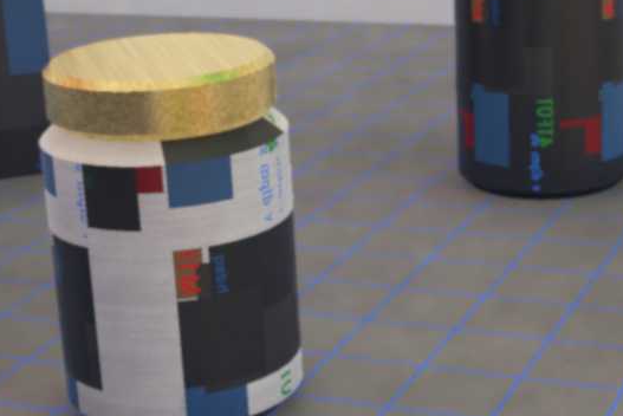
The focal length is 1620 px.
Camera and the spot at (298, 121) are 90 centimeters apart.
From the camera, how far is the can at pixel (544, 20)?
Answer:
71 centimeters
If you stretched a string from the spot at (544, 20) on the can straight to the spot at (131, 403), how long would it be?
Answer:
29.2 centimeters
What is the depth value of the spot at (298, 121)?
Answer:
90 centimeters
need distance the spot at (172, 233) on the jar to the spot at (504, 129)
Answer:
27.6 centimeters
